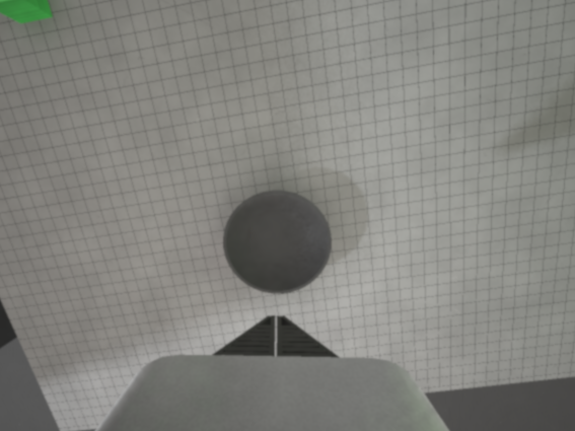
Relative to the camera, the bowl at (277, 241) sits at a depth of 27 centimeters.
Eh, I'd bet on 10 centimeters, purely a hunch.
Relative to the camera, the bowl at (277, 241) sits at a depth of 27 centimeters.
